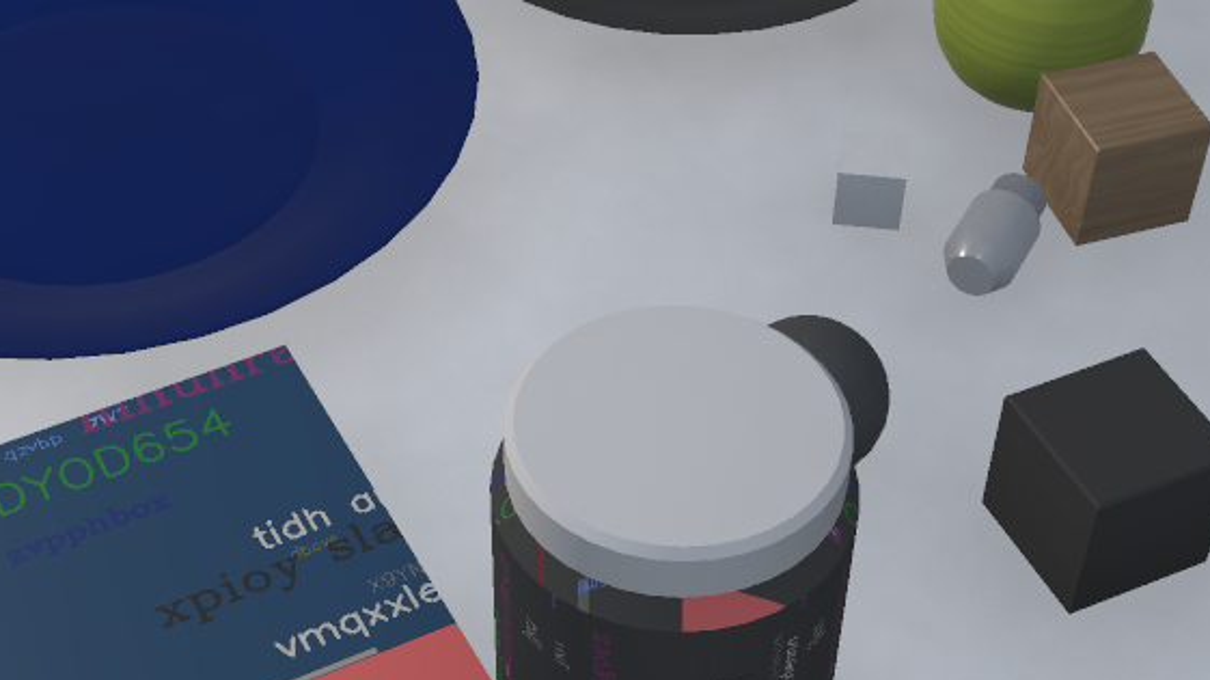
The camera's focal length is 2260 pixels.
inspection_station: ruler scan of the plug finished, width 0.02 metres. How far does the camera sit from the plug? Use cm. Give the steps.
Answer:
True size ≈ 2.0 cm (as stated)
Edges: (964, 215), (1027, 253)
Apparent size = √((1027 − 964)² + (253 − 215)²) = 74 px
Distance = focal length × true size ÷ apparent size = 2260 × 2.0 ÷ 74 = 61.1 cm
